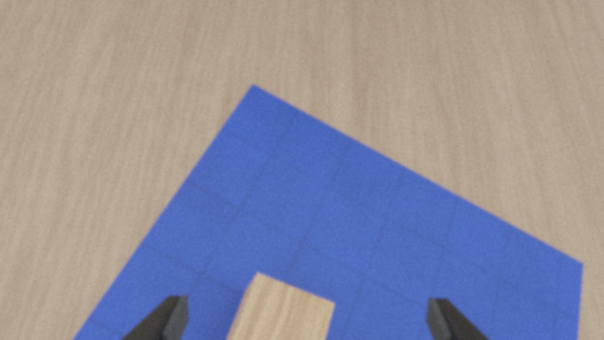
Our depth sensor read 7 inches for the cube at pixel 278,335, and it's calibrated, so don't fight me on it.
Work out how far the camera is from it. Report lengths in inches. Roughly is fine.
7 inches.
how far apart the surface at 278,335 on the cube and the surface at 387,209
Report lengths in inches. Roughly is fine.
4 inches.
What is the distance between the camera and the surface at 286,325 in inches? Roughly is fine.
7 inches.
